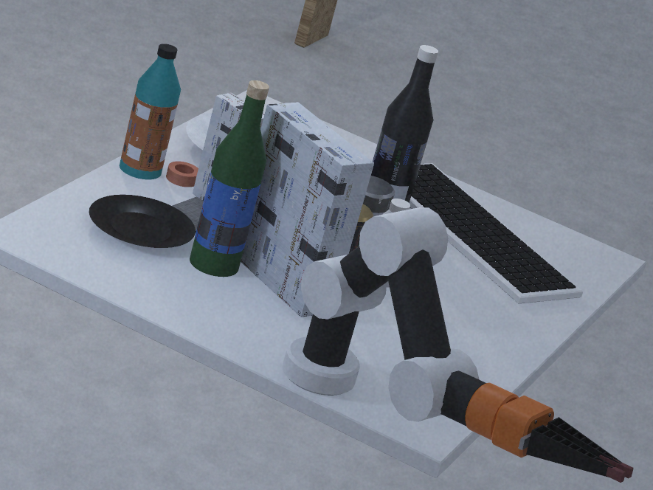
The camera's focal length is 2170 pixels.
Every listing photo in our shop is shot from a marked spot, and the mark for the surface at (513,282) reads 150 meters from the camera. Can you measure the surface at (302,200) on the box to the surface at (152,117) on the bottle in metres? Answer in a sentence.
It's about 0.38 meters.
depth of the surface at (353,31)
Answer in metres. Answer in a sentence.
The camera is 6.21 meters from the surface at (353,31).
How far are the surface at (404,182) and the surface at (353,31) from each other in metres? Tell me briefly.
approx 2.77 meters
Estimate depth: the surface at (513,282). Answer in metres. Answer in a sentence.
About 3.43 meters, going by the photo. Is 150 meters a typo?
